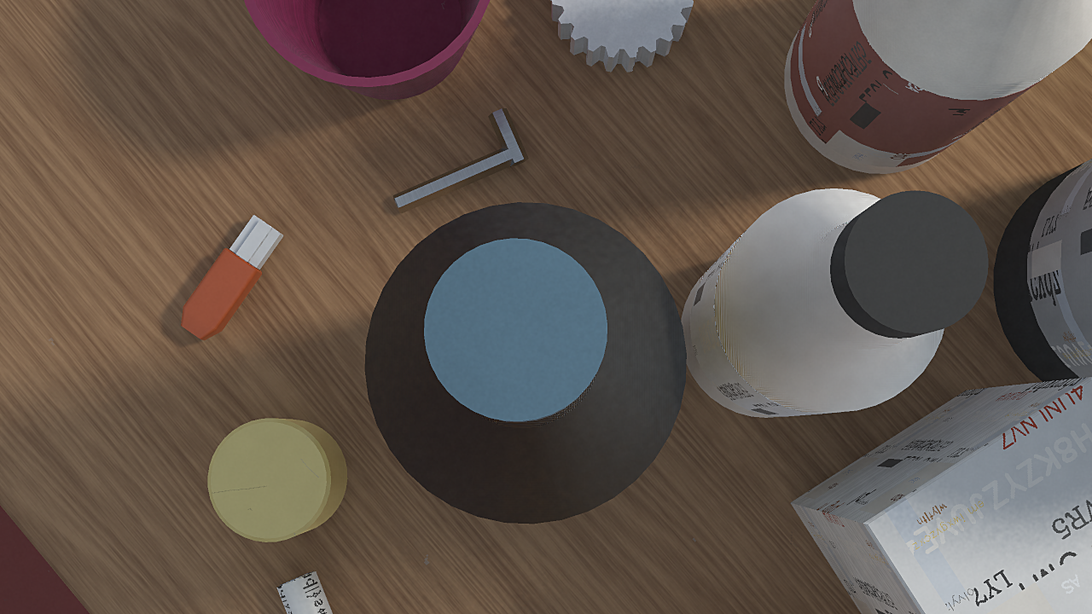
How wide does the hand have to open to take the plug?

The plug: about 1.5 cm.

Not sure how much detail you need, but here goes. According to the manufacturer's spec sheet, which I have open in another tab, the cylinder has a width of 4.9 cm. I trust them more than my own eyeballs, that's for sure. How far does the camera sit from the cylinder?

That's 51.4 cm.

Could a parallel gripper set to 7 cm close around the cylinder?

Yes.

